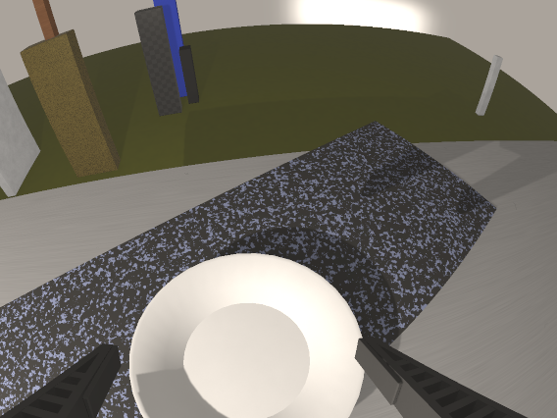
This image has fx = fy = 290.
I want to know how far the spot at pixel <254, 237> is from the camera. 26 cm.
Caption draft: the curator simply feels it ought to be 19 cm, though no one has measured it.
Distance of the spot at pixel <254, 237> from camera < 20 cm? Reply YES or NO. NO.
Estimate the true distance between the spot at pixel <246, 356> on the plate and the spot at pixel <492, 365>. 21 cm.
